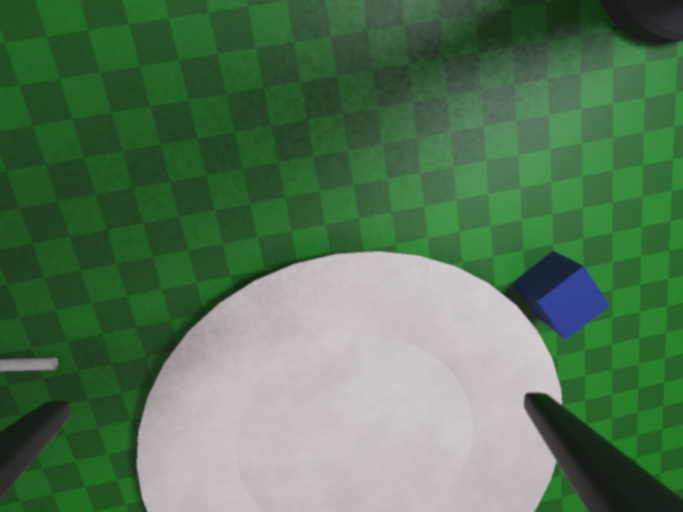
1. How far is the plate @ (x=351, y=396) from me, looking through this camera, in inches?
12.5 inches
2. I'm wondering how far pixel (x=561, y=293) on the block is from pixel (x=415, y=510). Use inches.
7.2 inches
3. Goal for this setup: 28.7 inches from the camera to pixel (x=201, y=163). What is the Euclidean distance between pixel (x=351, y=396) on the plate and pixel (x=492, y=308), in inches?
4 inches
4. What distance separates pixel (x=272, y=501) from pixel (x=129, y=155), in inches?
9.1 inches
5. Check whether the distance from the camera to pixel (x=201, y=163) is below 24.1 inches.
Yes
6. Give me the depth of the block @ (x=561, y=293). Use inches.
11.2 inches
